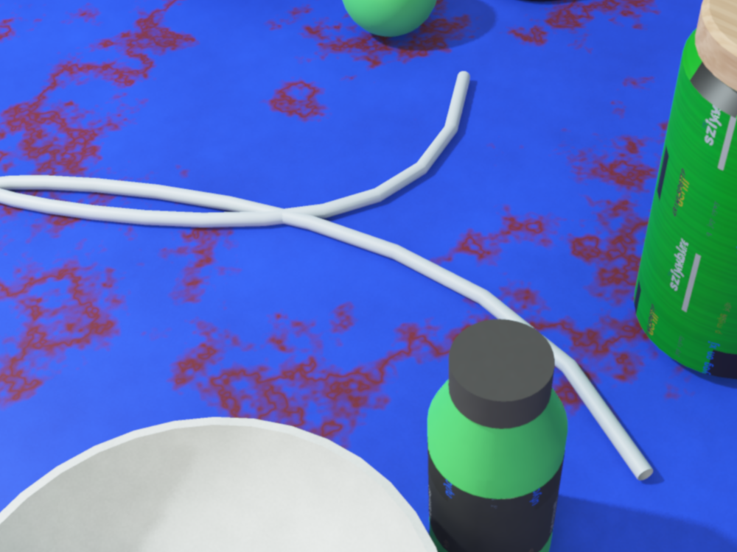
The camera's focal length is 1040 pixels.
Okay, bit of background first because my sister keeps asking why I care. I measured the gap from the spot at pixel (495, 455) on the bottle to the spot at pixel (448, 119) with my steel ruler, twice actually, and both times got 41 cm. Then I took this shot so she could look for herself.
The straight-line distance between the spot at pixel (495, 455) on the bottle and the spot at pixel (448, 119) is 41 cm.
